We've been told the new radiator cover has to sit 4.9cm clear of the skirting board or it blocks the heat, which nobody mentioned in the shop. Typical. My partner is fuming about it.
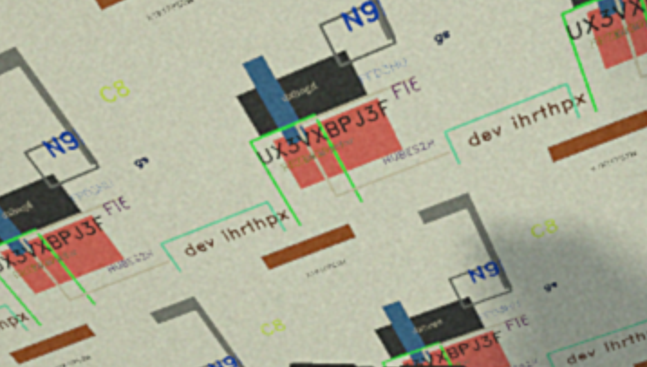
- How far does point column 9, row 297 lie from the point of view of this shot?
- 19.5cm
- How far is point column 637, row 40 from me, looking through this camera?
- 15.5cm
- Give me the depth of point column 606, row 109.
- 16.3cm
